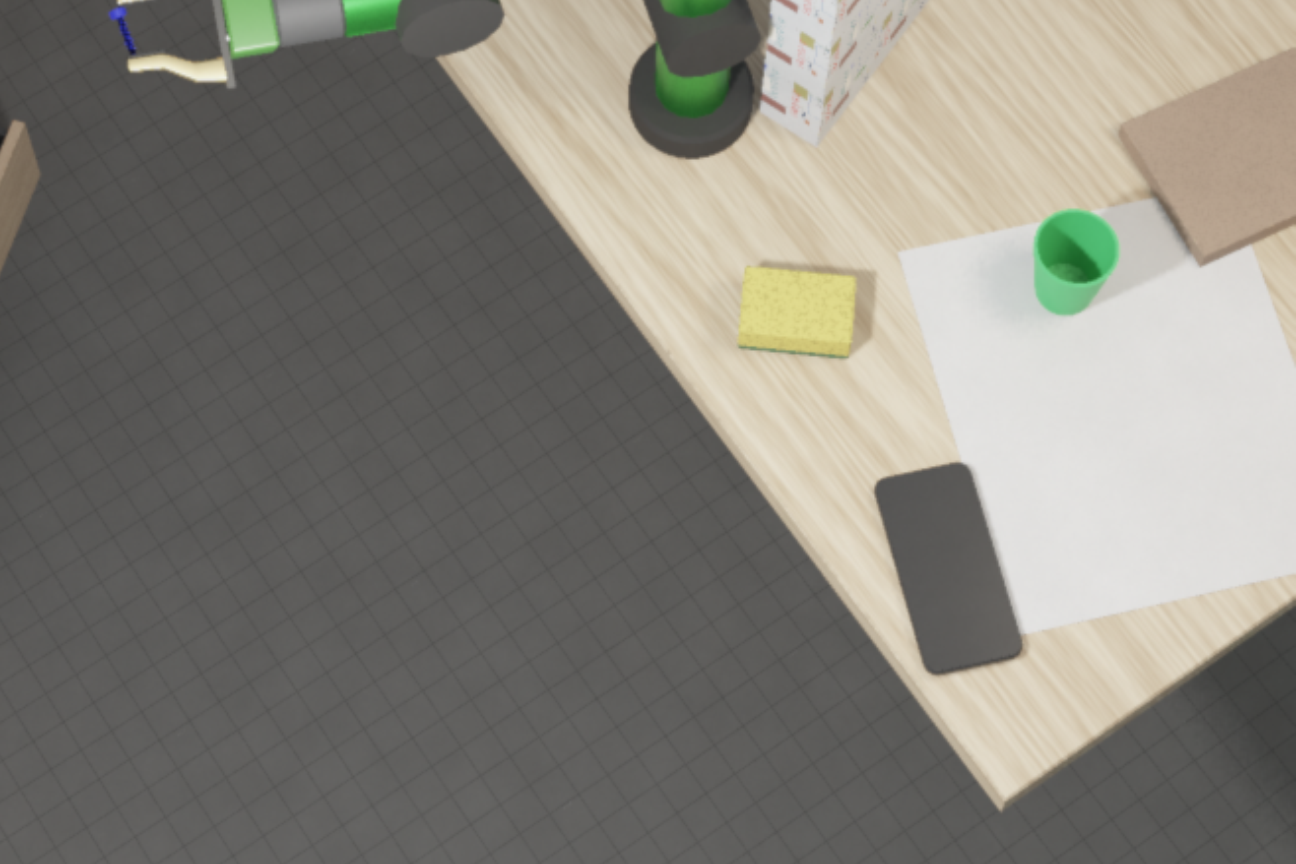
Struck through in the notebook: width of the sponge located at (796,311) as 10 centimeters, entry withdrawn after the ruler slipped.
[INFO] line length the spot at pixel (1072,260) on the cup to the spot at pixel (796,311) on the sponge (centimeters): 23
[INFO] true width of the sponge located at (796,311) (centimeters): 9
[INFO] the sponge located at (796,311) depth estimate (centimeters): 265
